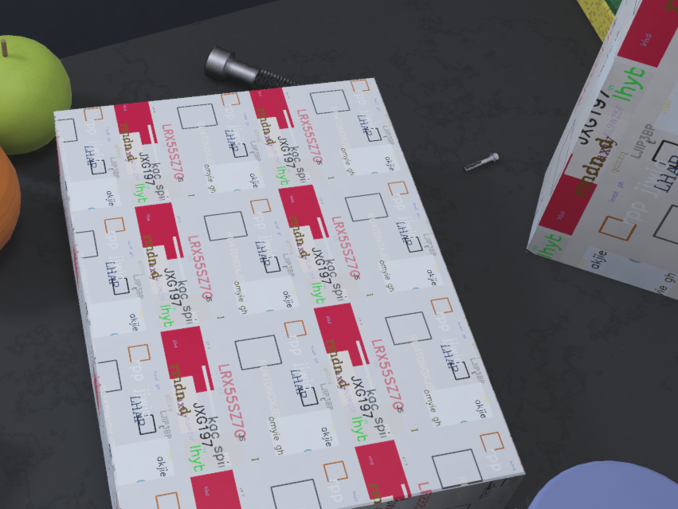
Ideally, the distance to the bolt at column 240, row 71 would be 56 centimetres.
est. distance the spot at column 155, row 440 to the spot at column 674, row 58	26.3 centimetres
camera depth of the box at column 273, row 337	47.6 centimetres
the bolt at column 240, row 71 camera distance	63.1 centimetres
